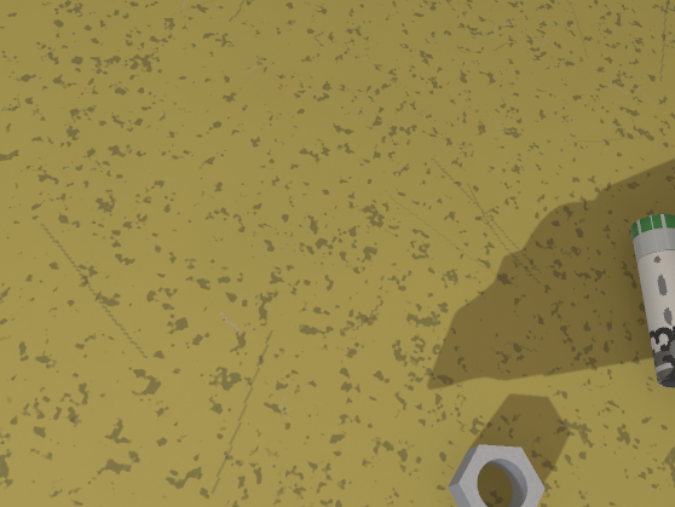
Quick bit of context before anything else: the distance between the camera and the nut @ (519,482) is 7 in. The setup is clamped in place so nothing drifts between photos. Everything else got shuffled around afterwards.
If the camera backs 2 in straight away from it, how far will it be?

9 in.

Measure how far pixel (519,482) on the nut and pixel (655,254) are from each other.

Roughly 3.3 in.

